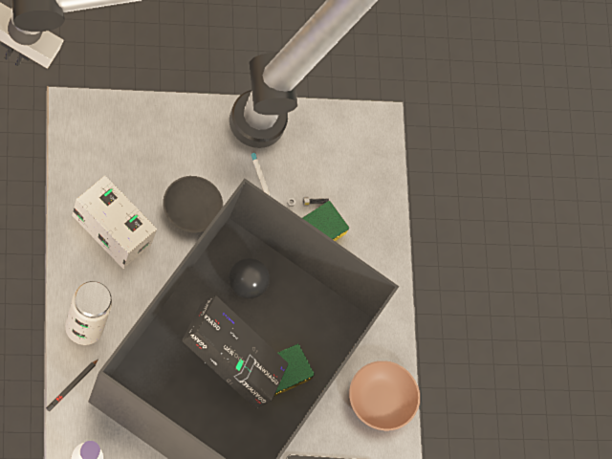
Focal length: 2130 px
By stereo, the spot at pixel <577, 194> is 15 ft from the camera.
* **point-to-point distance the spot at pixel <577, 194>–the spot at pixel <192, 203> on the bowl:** 4 ft
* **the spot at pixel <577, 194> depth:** 15 ft
